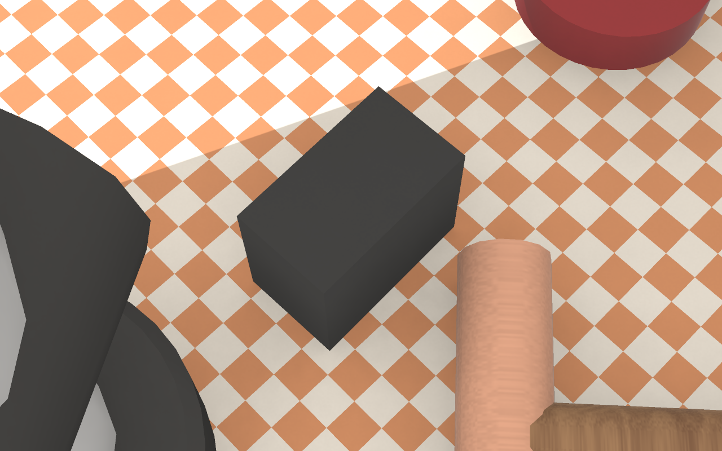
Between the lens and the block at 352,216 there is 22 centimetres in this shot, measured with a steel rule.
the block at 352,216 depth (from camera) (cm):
22
